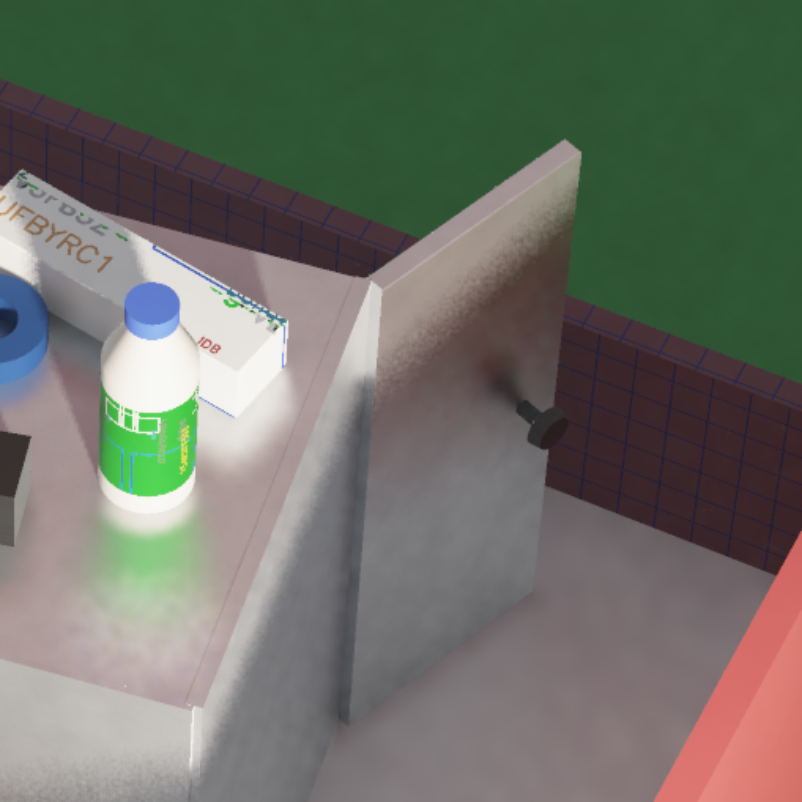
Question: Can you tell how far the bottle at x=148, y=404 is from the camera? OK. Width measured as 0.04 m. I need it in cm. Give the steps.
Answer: Actual size ≈ 4.0 cm, as given
Edge pixels: (99, 395), (197, 399)
Apparent size = sqrt((197 - 99)^2 + (399 - 395)^2) = 98 px
Focal length ≈ 6680 px
Depth = focal length * actual size / apparent size = 6680 * 4.0 / 98 = 272.7 cm
